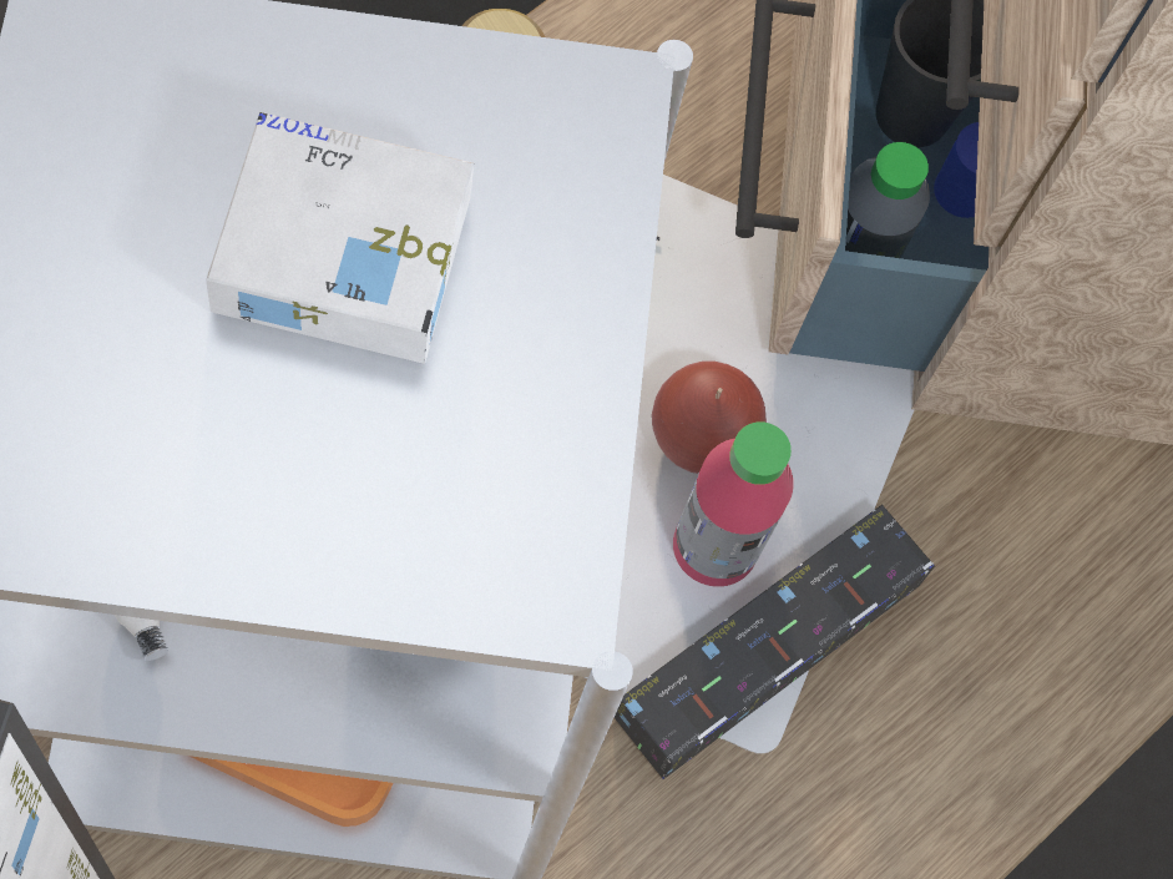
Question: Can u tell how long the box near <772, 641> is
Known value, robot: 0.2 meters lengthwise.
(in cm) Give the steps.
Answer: Physical span ~ 20.0 cm (as stated)
So the length is 20.0 cm.
